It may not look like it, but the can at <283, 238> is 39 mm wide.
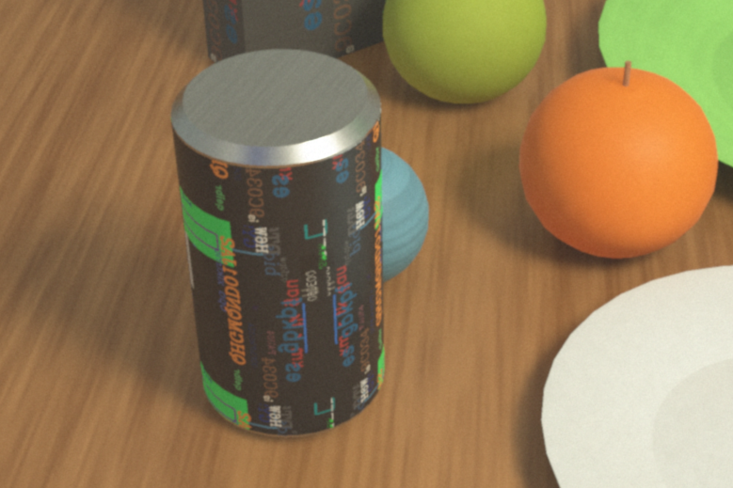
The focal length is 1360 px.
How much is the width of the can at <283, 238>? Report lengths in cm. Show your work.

True span: about 3.9 cm (as stated)
So the width is 3.9 cm.
